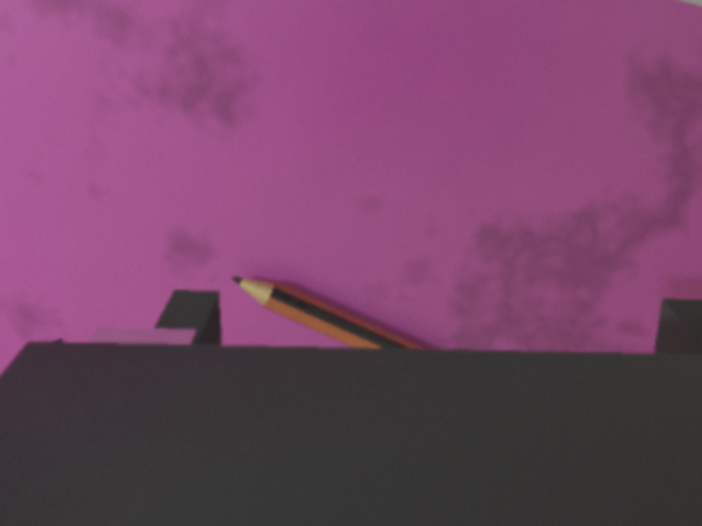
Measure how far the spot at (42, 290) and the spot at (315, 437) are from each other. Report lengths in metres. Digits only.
0.211

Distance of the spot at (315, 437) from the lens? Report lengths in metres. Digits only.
0.096

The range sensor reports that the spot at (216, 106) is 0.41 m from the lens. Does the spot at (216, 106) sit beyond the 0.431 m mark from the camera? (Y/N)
N.

